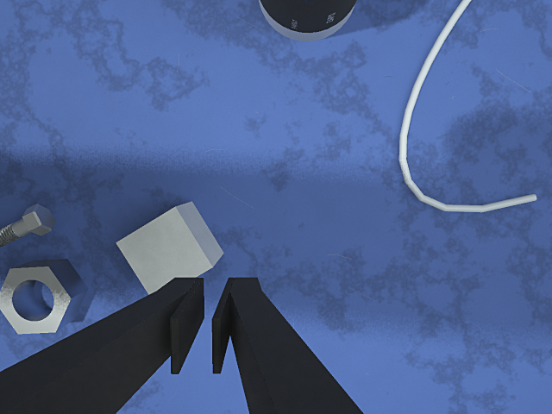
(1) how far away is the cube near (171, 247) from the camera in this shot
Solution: Around 21.1 centimetres
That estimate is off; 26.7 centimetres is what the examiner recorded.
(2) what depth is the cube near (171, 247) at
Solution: 26.7 centimetres
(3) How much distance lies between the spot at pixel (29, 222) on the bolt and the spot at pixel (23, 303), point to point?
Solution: Around 6.3 centimetres
